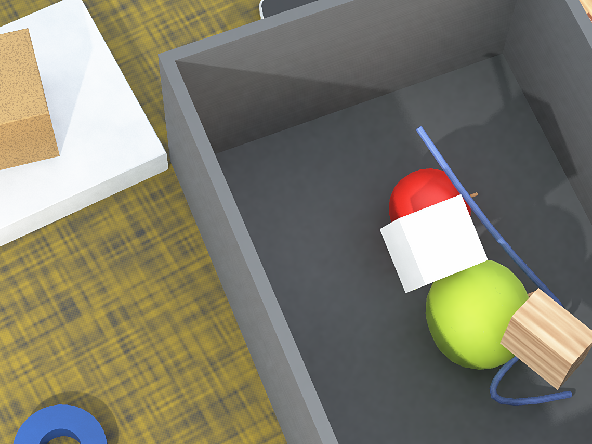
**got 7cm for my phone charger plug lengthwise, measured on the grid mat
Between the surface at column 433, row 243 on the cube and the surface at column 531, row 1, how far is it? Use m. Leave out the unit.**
0.23

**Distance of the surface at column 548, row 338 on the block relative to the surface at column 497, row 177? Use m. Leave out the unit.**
0.216

